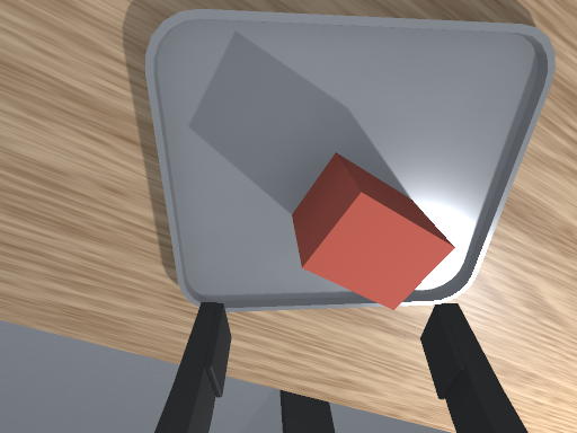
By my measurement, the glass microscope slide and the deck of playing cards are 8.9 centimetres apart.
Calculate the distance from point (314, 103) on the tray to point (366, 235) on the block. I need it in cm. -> 7.7
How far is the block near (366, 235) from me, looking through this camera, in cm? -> 16.1
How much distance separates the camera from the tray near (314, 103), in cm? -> 18.2
